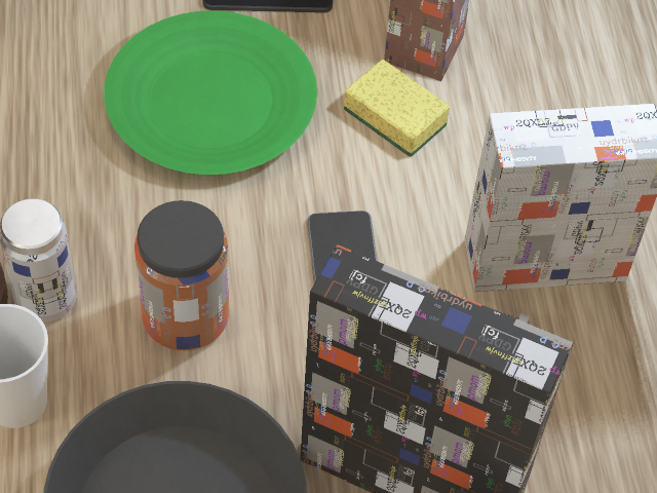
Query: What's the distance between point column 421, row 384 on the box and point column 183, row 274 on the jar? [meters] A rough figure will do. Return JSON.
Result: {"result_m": 0.3}
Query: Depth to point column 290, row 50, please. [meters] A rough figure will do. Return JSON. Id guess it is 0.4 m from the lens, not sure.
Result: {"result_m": 1.8}
